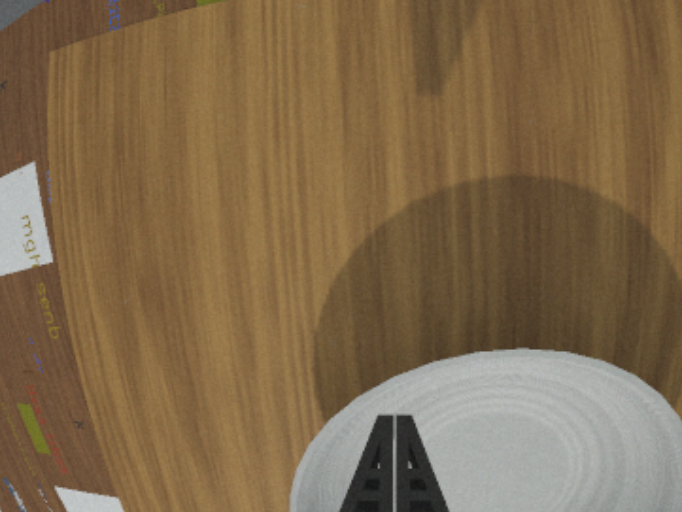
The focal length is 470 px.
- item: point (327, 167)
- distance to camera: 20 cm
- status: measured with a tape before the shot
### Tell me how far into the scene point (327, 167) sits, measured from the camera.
20 cm, going by the figure you gave.

